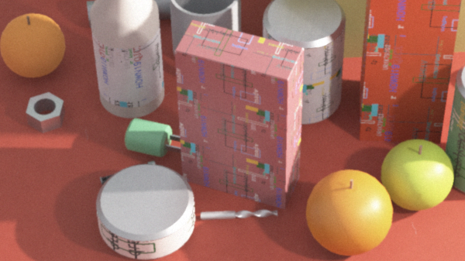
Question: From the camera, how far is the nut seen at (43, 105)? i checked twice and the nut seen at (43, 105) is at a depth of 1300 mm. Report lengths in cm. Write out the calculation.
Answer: Distance from the camera = 130.0 cm (your figure)
So the depth is 130.0 cm.
